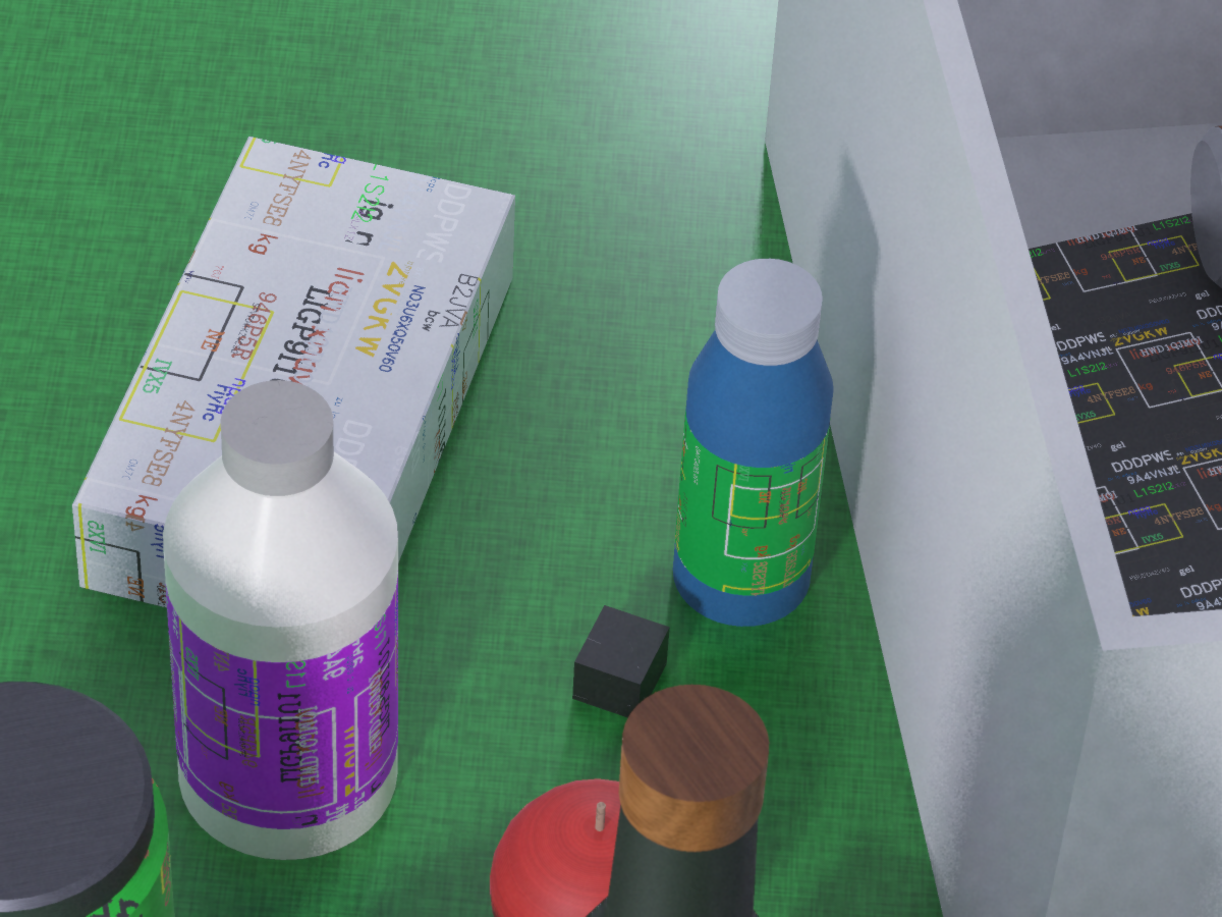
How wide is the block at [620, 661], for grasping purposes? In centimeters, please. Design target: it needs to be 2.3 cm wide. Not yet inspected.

2.6 centimetres

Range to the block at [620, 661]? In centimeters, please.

118.8 centimetres

